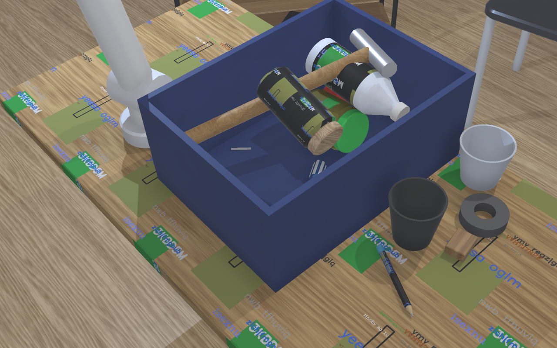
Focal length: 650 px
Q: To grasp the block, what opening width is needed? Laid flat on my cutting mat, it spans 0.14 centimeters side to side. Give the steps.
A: 0.14 centimeters can't be right, so I'll go by the picture.
Distance ≈ 93.9 cm
Edges: (451, 238), (471, 251)
Size in pixels = √((471 − 451)² + (251 − 238)²) = 24 px
Physical size = distance × size in pixels ÷ focal length = 93.9 × 24 ÷ 650 = 3.5 cm
